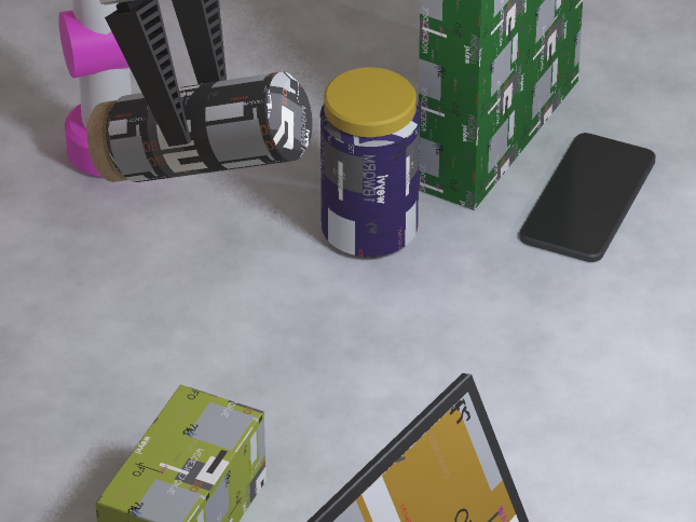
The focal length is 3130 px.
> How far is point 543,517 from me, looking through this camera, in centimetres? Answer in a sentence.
Point 543,517 sits about 223 centimeters away.
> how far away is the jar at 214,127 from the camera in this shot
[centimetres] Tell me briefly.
209 centimeters.
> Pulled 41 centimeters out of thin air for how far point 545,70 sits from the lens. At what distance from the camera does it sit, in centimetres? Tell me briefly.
About 252 centimeters from the camera.
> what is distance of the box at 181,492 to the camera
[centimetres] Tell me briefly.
About 215 centimeters.
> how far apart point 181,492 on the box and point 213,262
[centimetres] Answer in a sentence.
That's roughly 32 centimeters.
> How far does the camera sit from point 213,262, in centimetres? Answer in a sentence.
That's 243 centimeters.
